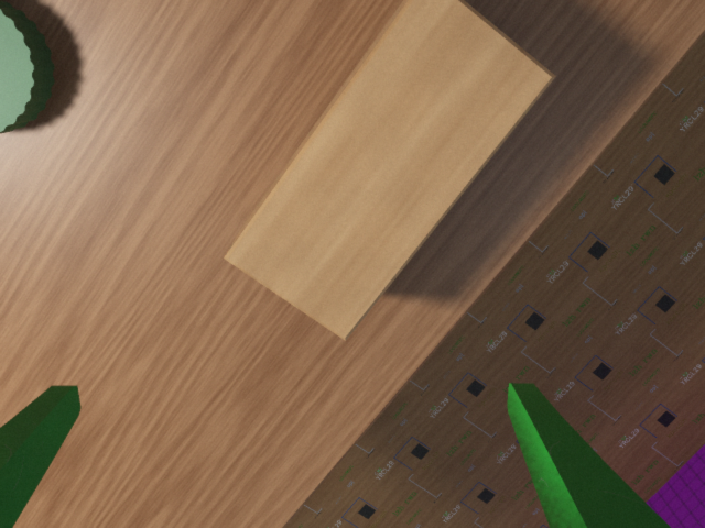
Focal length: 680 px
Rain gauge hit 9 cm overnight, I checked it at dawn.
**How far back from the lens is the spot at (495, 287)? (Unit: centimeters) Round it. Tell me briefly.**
Depth: 131 cm.

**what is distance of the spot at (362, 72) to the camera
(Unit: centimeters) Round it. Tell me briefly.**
Roughly 25 cm.

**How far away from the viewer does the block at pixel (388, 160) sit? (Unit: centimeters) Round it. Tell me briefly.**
Somewhere near 25 cm.

